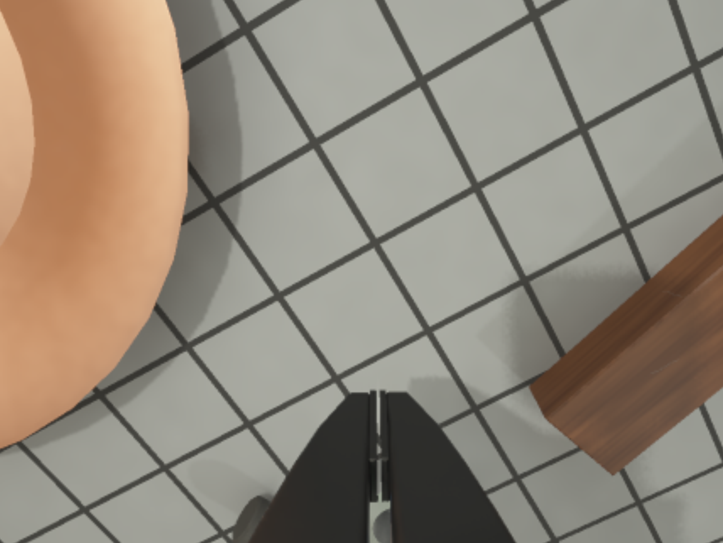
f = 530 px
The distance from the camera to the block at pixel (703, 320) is 0.166 m.
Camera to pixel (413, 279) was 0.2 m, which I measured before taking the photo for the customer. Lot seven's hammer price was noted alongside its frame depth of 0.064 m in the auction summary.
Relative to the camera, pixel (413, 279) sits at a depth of 0.2 m.
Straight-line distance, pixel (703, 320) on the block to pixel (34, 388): 0.233 m.
